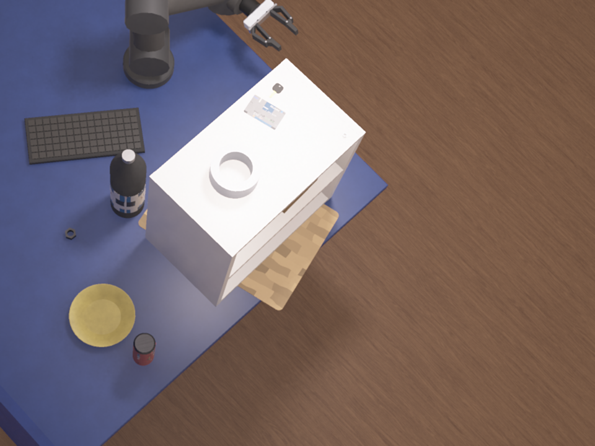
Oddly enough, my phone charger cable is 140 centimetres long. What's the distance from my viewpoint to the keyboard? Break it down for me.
Actual size ≈ 29.9 cm
Opposite edges: (26, 141), (141, 129)
Size in pixels = √((141 − 26)² + (141 − 129)²) = 116 px
Focal length ≈ 1040 px
Distance = focal length × actual size / size in pixels = 1040 × 29.9 / 116 = 268.1 cm
